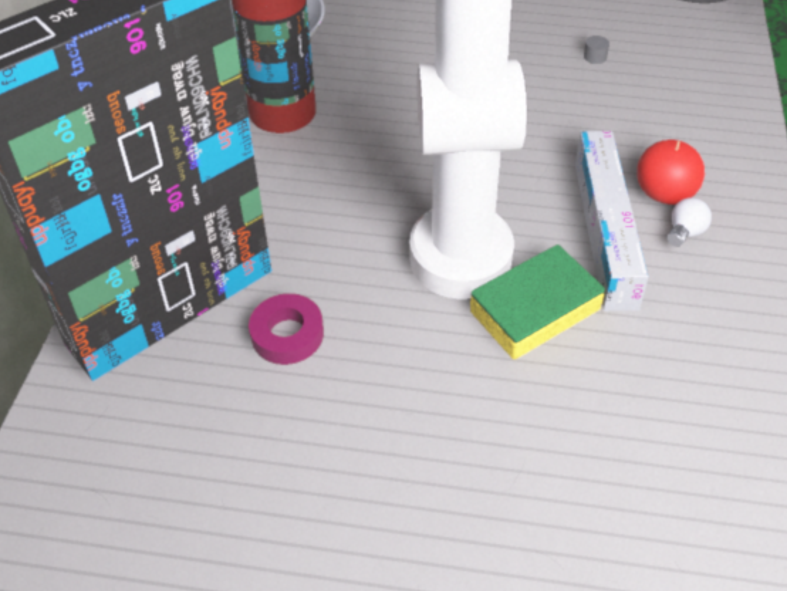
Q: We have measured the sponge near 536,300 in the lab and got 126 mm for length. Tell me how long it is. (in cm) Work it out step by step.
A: True size ≈ 12.6 cm (your figure)
So the length is 12.6 cm.
